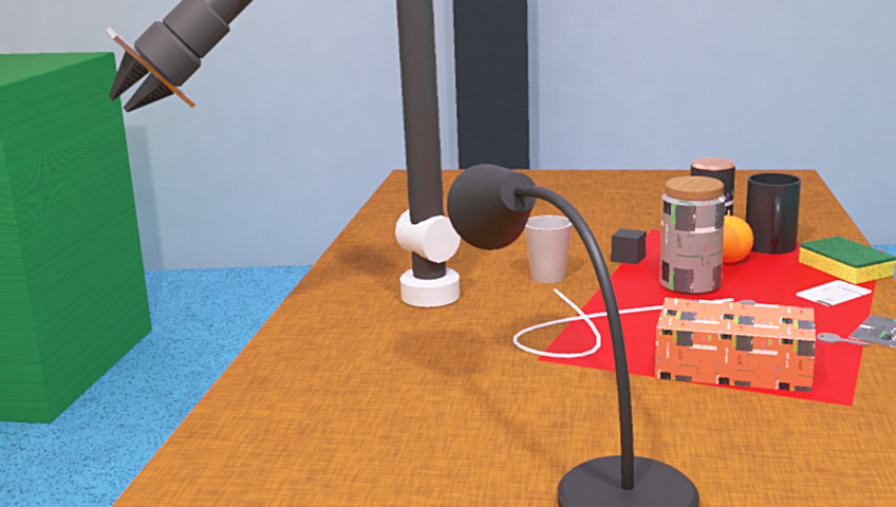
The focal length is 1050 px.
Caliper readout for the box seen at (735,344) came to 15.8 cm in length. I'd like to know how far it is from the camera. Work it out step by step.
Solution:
Real size ≈ 15.8 cm (as stated)
Opposite edges: (656, 339), (813, 350)
Size in pixels = √((813 − 656)² + (350 − 339)²) = 157 px
Depth = focal length × real size ÷ size in pixels = 1050 × 15.8 ÷ 157 = 105.7 cm
